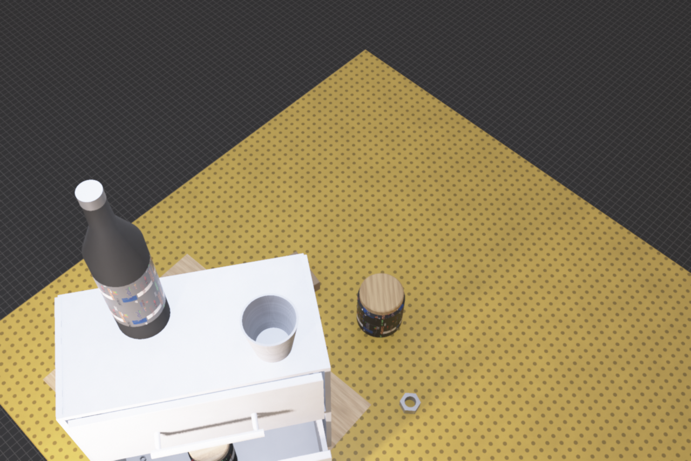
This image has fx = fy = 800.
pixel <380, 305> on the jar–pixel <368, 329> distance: 7.9 centimeters
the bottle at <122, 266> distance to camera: 96 centimeters
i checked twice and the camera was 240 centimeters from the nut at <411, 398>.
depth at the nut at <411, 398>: 240 centimeters
